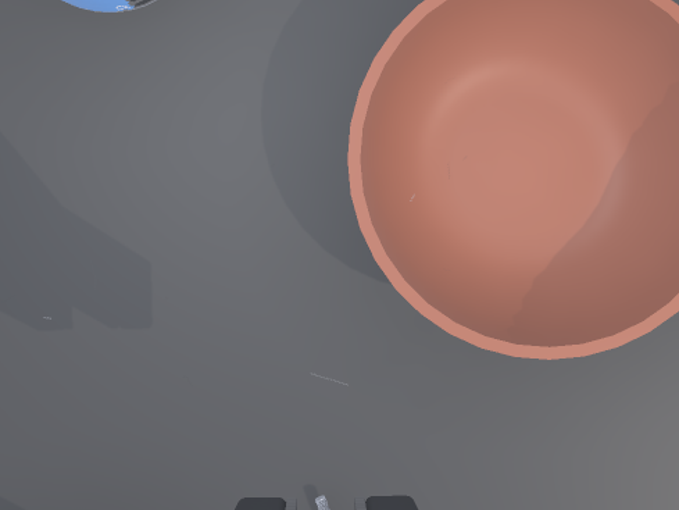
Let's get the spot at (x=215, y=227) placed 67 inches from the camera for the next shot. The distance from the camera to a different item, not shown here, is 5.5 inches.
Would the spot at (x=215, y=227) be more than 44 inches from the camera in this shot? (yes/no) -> No
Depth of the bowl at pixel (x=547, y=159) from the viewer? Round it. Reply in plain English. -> The bowl at pixel (x=547, y=159) is at a depth of 8 inches.
